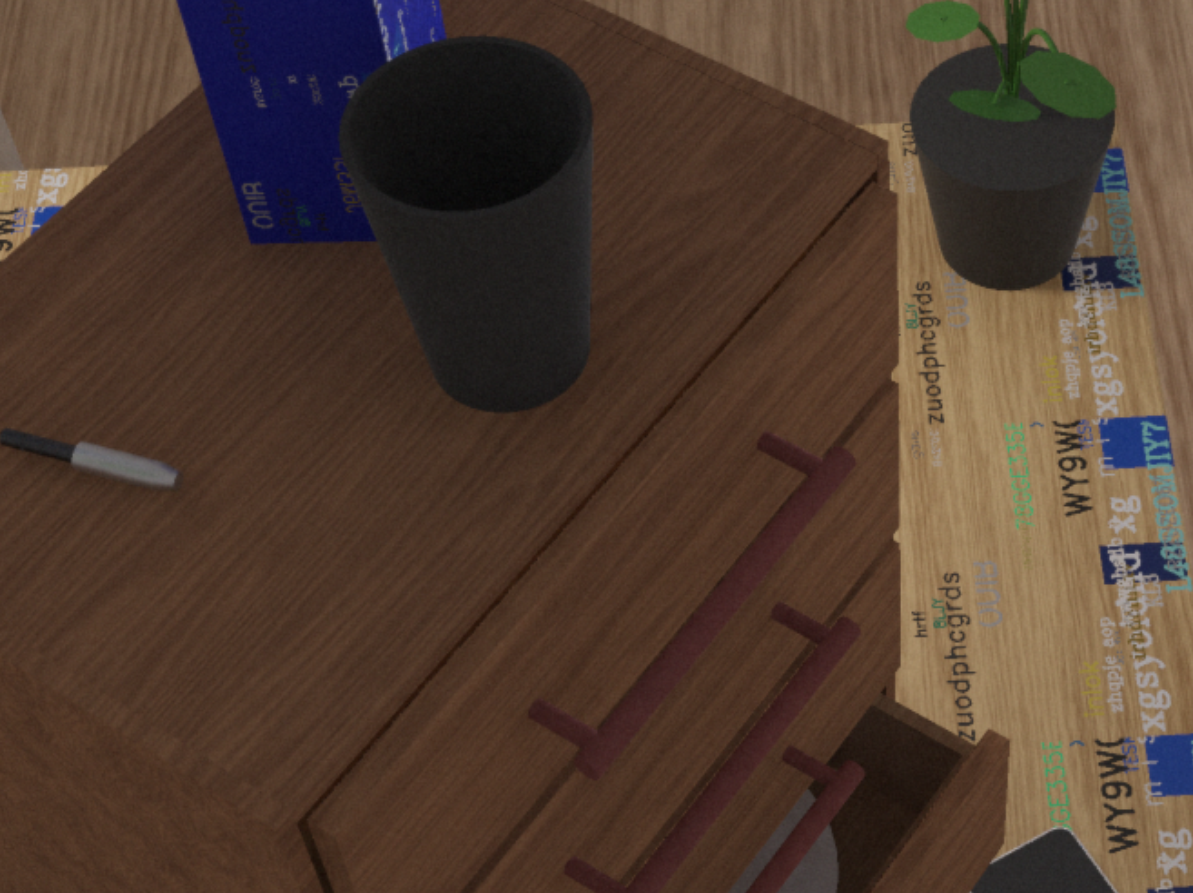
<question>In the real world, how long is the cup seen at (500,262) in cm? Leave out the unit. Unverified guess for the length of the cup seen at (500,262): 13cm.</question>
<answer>12.8</answer>
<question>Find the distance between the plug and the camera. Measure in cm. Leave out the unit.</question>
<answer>88.7</answer>
